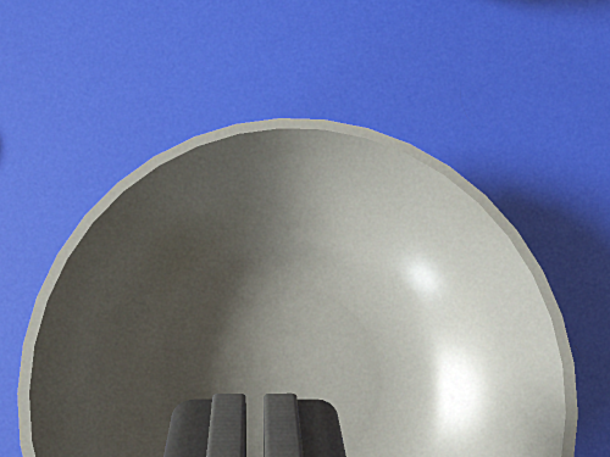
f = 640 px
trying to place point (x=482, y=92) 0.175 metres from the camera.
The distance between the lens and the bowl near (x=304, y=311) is 0.202 metres.
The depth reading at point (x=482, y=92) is 0.227 metres.
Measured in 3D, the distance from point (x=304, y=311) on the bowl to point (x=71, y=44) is 0.125 metres.
